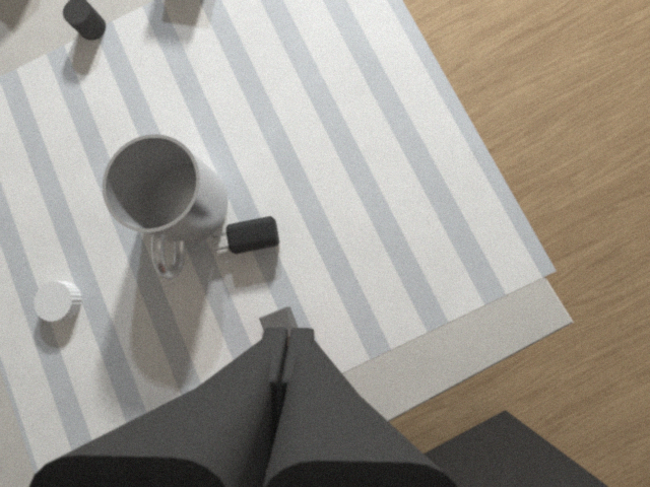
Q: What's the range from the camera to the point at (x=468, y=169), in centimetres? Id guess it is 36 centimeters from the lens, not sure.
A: Roughly 40.6 centimeters
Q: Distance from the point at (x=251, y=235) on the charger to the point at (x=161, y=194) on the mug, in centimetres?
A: Roughly 10.8 centimeters
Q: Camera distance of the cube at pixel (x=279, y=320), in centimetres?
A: Roughly 37.5 centimeters
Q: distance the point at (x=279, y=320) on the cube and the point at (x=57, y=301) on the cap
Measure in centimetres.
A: Roughly 21.7 centimeters
